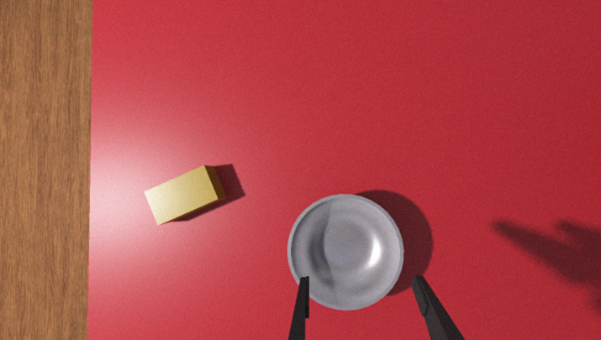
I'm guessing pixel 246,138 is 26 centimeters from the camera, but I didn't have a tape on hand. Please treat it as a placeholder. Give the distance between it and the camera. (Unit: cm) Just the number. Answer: 29.6
